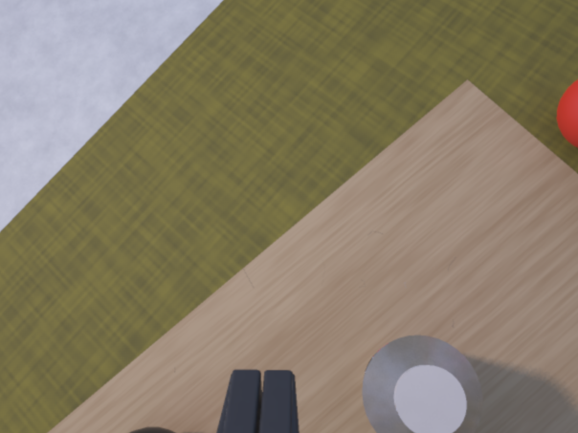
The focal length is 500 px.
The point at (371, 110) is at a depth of 40.2 cm.
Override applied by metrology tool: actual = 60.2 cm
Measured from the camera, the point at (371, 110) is 60.2 cm away.
